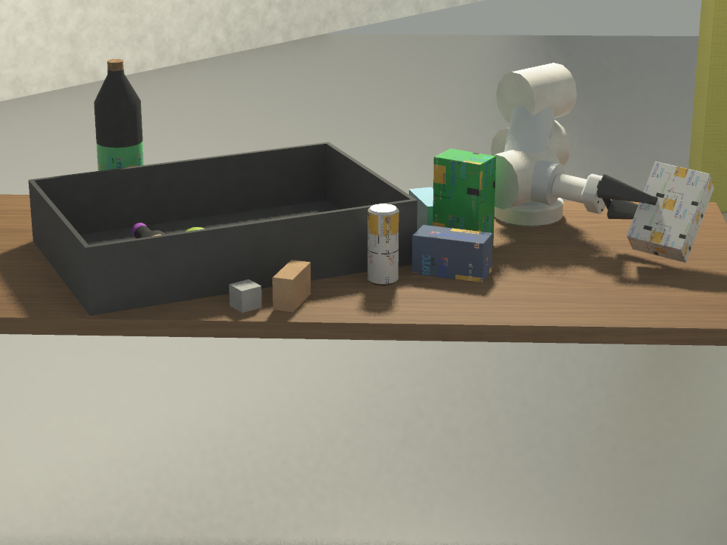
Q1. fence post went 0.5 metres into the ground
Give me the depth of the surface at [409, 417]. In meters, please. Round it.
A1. 3.7 metres

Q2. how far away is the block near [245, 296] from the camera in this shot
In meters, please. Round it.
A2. 2.7 metres

